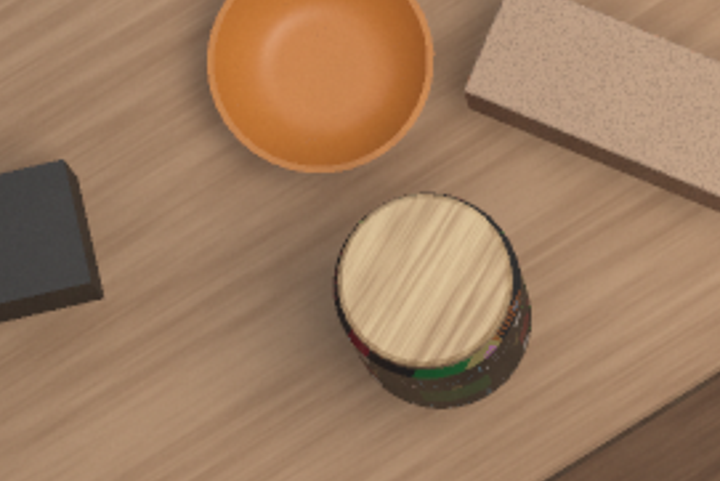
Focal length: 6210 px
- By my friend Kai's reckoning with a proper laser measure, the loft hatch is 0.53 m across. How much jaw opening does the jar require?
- 0.08 m
